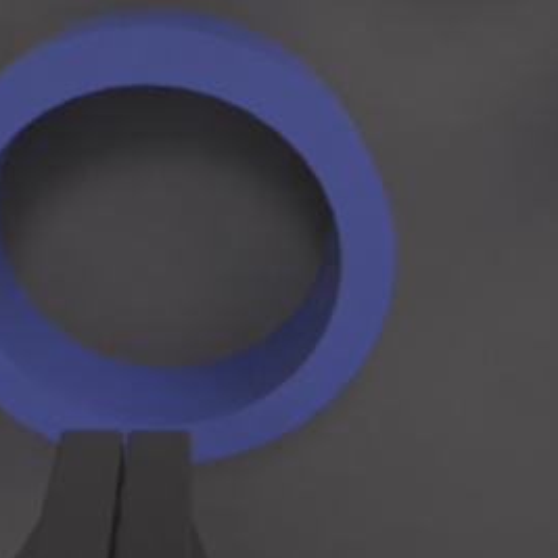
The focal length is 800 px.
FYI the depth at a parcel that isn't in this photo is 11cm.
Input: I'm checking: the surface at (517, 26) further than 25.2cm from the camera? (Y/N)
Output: N.
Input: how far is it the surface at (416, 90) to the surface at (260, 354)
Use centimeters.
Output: 6.9cm.
